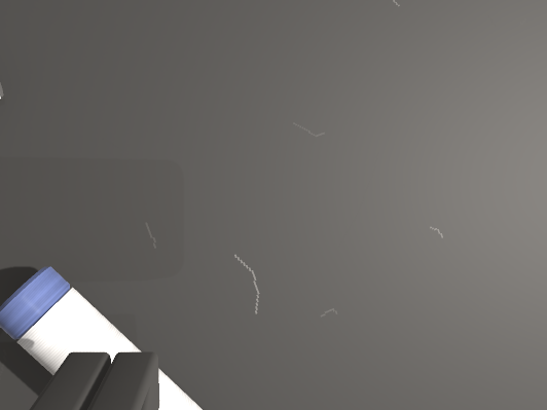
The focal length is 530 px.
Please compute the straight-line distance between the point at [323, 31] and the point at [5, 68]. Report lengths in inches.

The direct distance between the point at [323, 31] and the point at [5, 68] works out to 3.7 inches.

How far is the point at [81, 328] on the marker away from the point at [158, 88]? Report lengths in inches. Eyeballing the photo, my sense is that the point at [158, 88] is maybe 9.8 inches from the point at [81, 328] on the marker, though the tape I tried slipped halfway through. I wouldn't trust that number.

The 3D distance between the point at [81, 328] on the marker and the point at [158, 88] comes to 2.7 inches.

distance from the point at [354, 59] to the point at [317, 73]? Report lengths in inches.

Measured point to point, the point at [354, 59] and the point at [317, 73] are 0.5 inches apart.

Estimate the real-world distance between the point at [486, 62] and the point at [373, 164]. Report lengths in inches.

Between the point at [486, 62] and the point at [373, 164], the distance is 2 inches.

